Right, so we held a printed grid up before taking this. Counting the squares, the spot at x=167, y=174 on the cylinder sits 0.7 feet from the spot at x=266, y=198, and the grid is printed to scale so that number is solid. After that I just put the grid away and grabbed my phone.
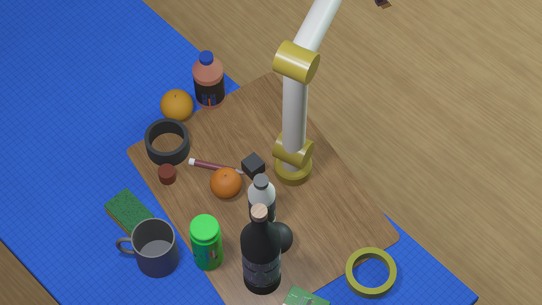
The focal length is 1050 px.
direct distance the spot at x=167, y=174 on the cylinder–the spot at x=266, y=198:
0.7 feet.
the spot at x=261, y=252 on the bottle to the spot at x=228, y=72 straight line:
4.5 feet.
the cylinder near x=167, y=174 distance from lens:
6.1 feet.
